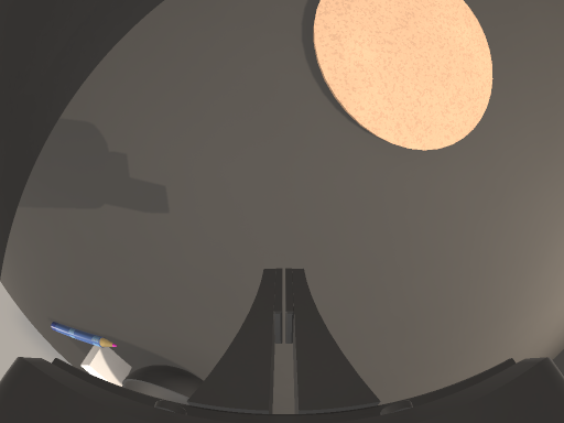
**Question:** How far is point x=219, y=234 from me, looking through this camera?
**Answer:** 5.1 inches

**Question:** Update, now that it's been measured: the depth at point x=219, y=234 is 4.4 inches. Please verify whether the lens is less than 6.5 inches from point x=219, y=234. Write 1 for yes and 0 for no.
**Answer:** 1

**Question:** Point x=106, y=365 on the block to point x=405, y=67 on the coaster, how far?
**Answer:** 12.2 inches

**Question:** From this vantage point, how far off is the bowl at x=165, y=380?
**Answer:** 5.2 inches

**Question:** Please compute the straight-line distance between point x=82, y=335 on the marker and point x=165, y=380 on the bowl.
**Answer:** 4.5 inches

